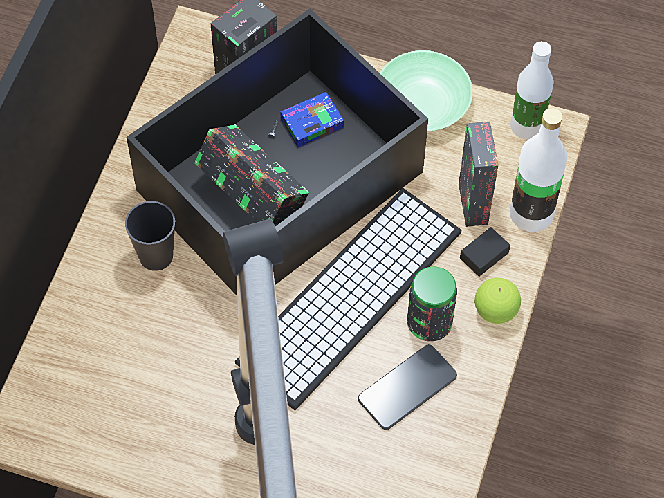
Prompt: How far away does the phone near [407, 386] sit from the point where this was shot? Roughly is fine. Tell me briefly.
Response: Estimated at 2.7 m.

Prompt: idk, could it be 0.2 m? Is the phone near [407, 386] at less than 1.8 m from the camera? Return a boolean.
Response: false

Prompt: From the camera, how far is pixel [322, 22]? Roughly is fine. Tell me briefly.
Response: About 2.9 m from the camera.

